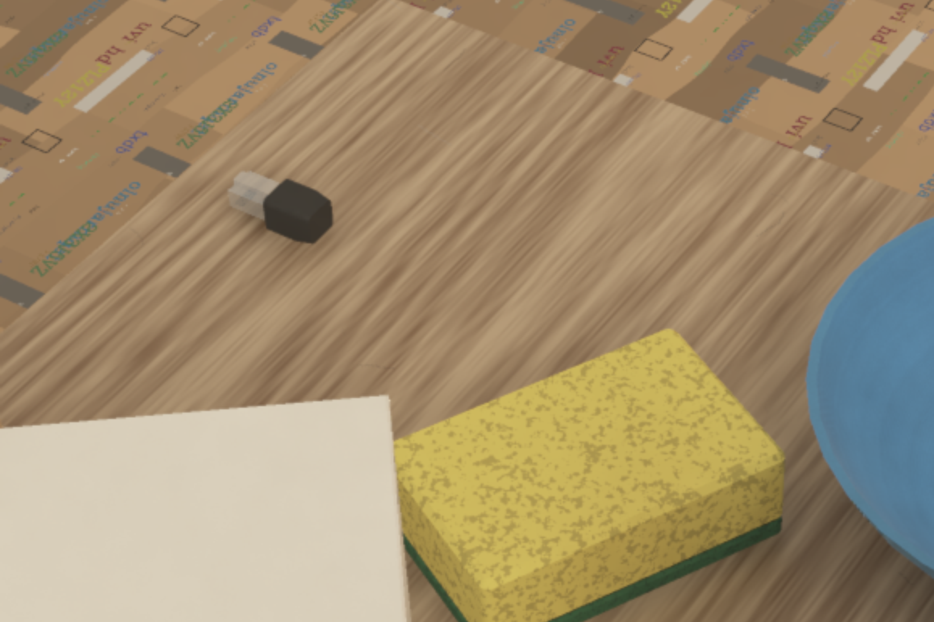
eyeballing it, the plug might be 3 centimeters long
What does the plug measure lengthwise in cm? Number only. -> 3.5
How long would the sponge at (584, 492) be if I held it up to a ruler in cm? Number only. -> 10.3
